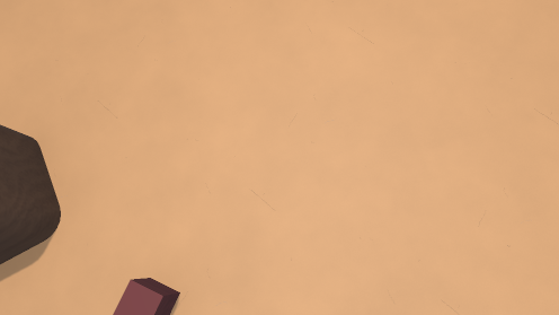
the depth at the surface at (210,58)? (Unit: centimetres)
31.2 centimetres.
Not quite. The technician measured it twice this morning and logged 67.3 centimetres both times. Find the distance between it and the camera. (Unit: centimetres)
67.3 centimetres.
